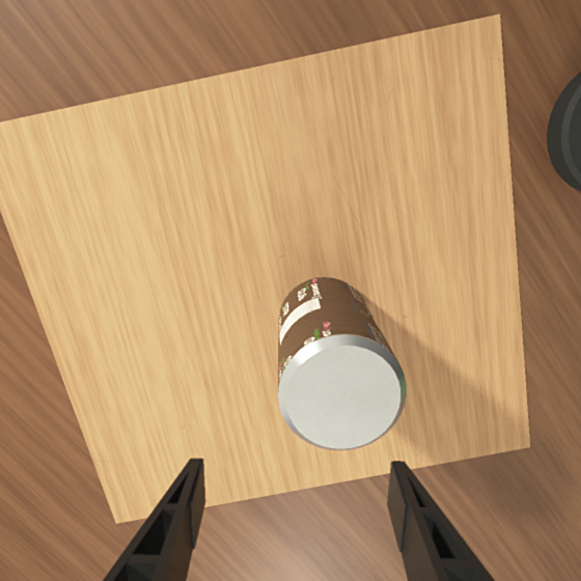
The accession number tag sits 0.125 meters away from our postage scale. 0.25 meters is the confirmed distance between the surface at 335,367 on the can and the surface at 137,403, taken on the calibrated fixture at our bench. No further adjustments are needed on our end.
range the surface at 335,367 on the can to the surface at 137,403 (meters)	0.25
